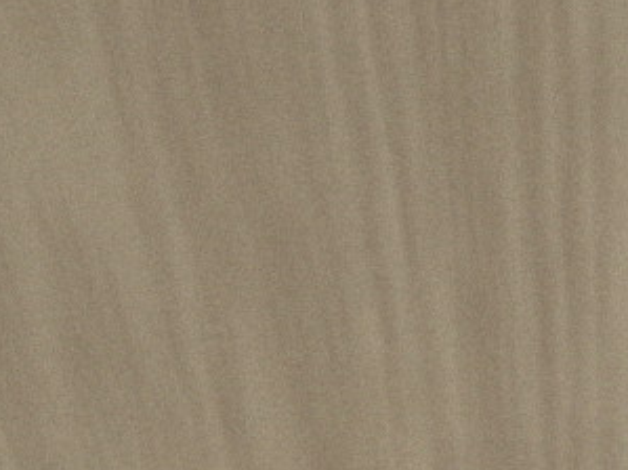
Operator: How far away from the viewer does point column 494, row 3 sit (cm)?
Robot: 14.5
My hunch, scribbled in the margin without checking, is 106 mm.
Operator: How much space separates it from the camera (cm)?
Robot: 14.5
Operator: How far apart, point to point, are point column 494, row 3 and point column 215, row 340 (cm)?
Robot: 8
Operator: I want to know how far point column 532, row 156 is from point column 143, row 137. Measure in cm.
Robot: 7
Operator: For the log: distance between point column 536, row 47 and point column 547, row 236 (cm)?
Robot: 3.4
